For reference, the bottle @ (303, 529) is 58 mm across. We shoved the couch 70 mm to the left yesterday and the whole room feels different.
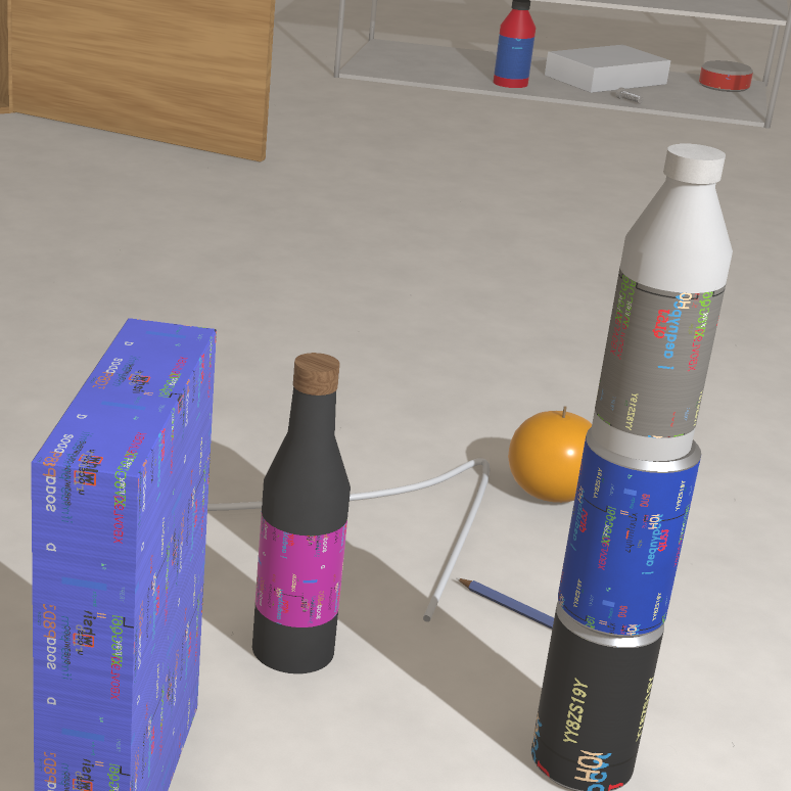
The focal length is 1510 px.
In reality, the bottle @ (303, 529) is 58 mm wide.
